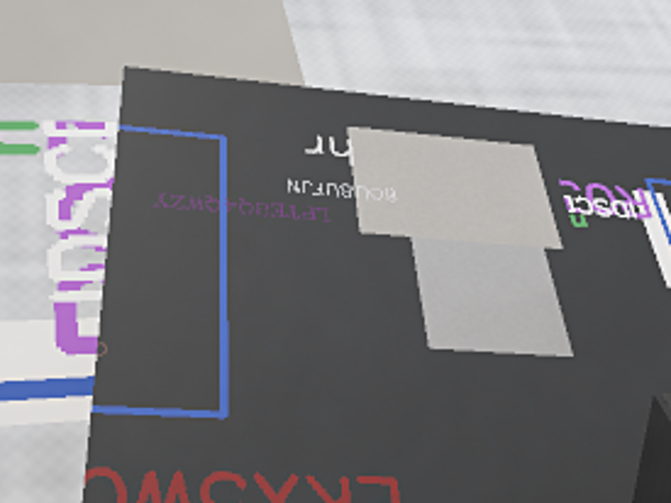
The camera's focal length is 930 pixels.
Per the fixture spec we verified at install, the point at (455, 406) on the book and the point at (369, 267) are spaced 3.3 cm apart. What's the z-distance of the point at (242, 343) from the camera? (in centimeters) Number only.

16.2

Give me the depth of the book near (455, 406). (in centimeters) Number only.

16.2

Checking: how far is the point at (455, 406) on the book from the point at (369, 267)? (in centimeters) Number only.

3.3

